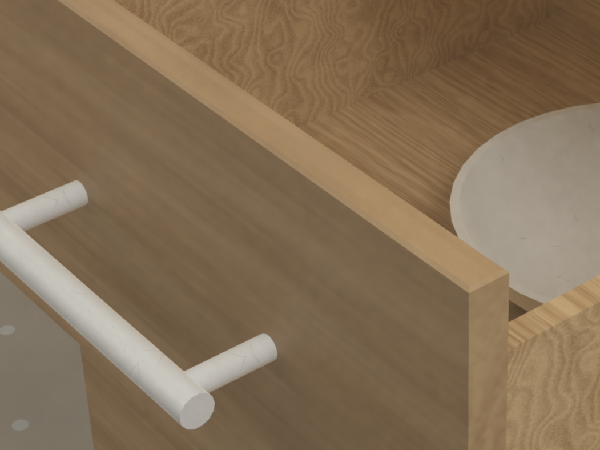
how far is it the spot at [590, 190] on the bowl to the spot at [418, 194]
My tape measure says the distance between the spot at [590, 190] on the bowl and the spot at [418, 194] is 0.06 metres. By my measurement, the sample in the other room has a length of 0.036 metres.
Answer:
0.06 metres
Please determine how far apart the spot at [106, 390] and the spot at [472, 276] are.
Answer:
about 0.314 metres
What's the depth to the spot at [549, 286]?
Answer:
about 0.662 metres
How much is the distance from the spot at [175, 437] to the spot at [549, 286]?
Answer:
about 0.143 metres
